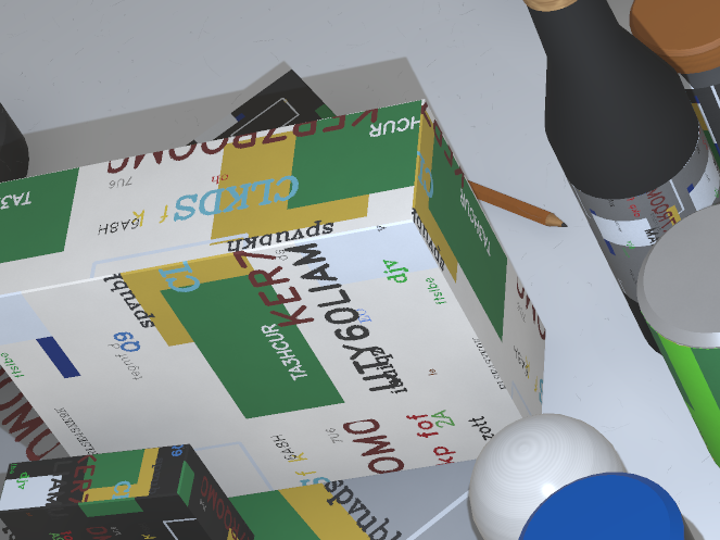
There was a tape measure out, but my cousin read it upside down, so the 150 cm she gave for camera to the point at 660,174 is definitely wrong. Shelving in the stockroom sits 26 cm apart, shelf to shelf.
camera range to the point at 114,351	123.9 cm.
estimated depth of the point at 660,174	118.1 cm.
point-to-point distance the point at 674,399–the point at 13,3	51.6 cm.
